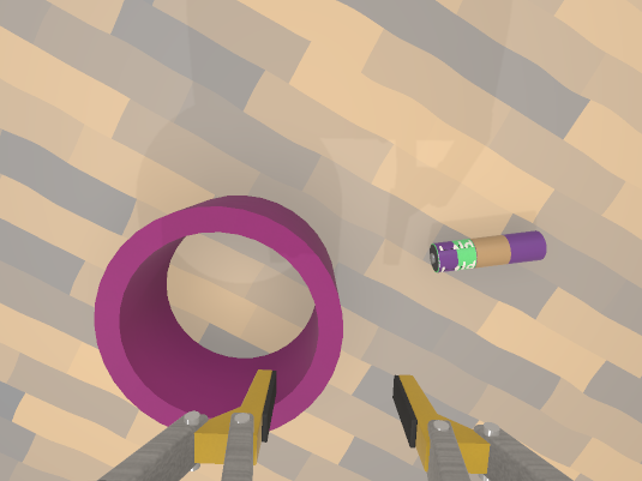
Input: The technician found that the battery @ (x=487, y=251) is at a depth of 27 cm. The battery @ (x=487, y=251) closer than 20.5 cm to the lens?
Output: No
